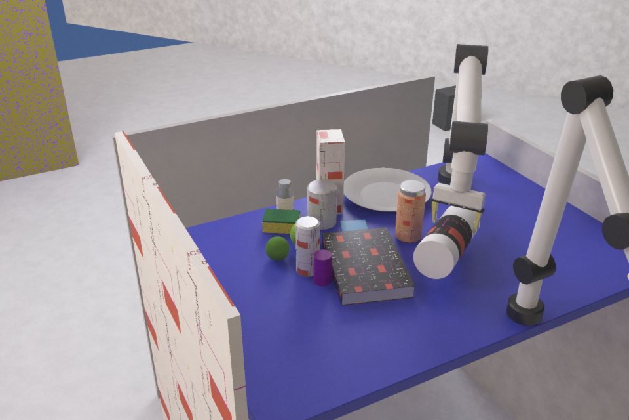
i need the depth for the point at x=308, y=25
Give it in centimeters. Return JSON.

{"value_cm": 530.8}

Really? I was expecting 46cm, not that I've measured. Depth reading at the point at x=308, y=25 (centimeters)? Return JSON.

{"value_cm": 530.8}

